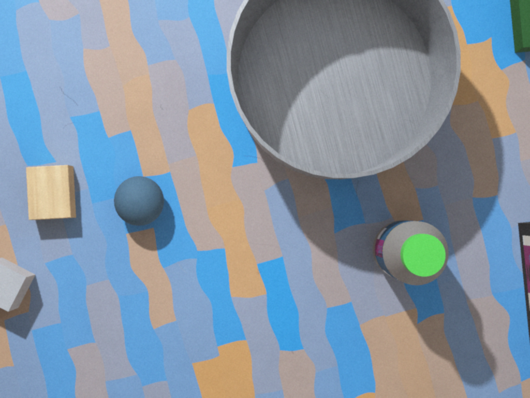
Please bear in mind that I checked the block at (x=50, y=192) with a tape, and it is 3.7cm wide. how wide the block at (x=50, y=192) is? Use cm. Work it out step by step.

Real span ≈ 3.7 cm (your figure)
So the width is 3.7 cm.
